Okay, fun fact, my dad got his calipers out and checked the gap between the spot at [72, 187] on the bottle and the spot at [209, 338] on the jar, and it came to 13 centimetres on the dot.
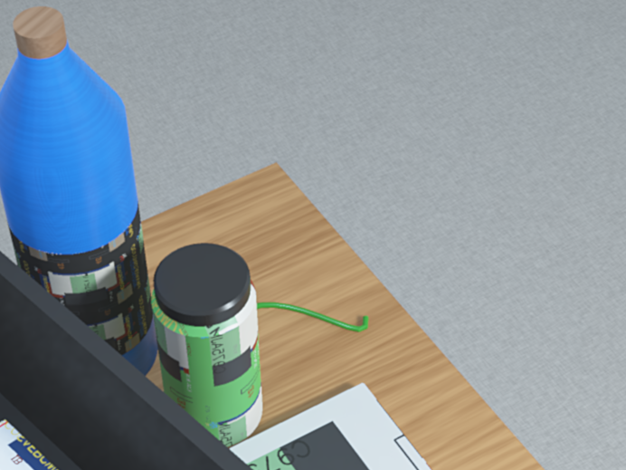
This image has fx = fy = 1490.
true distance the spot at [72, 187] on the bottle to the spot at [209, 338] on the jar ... 13 centimetres
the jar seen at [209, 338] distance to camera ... 95.5 centimetres
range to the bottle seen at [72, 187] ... 92.7 centimetres
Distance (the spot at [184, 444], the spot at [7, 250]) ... 164.8 centimetres
